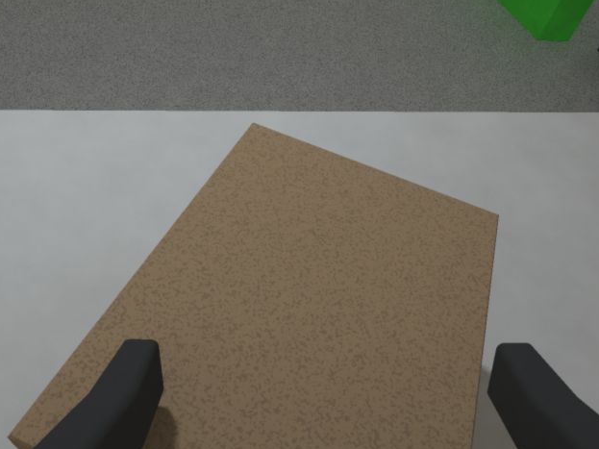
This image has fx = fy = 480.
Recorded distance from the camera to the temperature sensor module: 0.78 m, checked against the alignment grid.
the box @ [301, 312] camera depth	0.166 m
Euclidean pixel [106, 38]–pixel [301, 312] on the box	1.912 m
